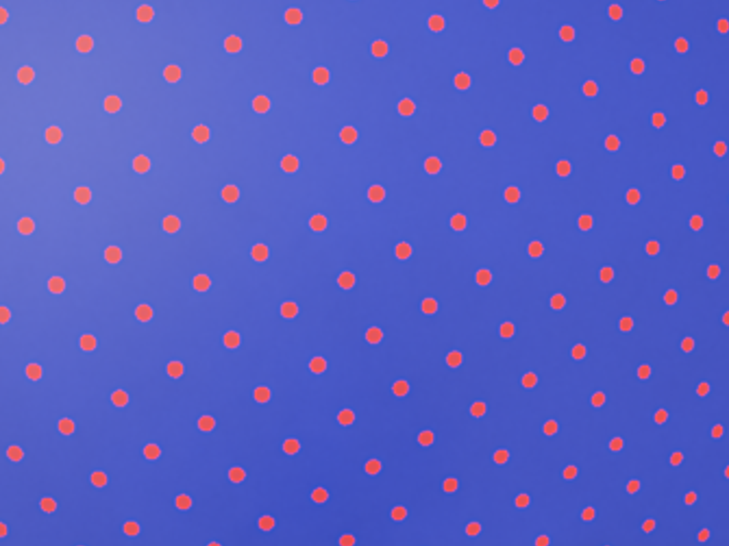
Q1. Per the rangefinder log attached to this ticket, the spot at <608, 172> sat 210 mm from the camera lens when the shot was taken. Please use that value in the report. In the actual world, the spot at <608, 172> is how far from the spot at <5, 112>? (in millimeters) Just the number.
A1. 148

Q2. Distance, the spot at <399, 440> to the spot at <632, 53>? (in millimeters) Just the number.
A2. 116

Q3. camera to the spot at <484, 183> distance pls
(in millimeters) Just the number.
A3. 204

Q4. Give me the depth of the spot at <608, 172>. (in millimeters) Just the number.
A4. 210

